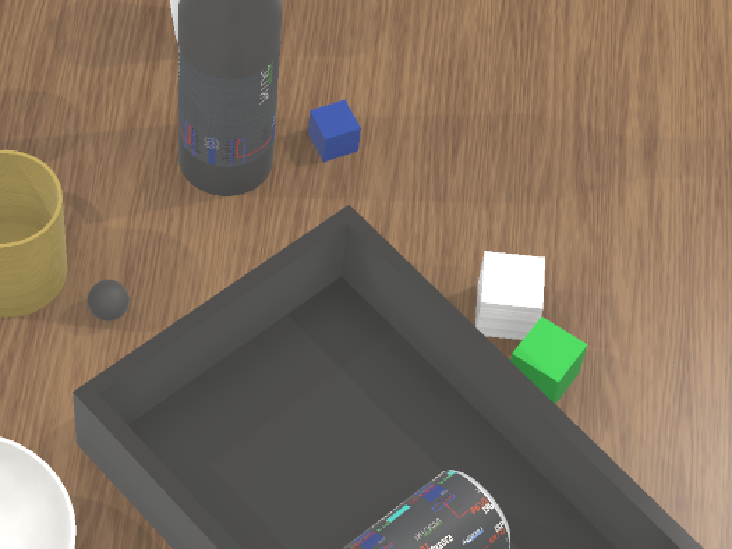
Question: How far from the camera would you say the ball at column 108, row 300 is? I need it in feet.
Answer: 5.6

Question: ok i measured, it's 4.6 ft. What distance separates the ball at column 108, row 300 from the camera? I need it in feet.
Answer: 4.6

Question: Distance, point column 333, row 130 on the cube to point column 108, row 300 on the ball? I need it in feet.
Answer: 0.6

